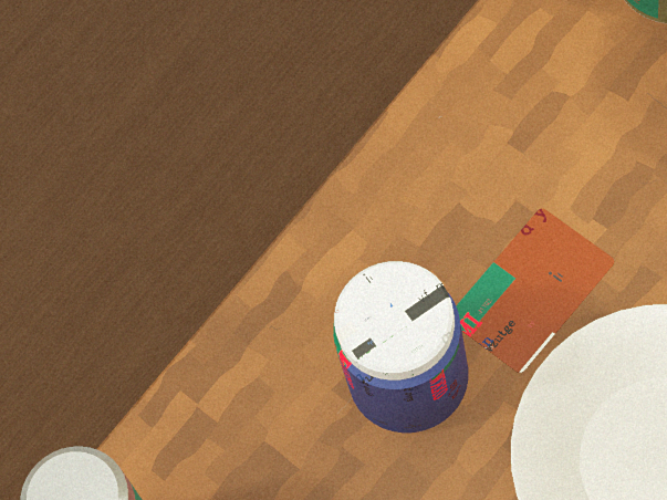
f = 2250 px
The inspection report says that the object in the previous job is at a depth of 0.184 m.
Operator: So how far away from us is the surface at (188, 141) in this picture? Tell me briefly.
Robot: Roughly 2.256 m.
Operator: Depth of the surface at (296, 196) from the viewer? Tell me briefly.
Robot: It's 2.22 m away.
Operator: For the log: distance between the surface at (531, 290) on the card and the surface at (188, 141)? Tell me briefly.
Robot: Around 1.042 m, point to point.
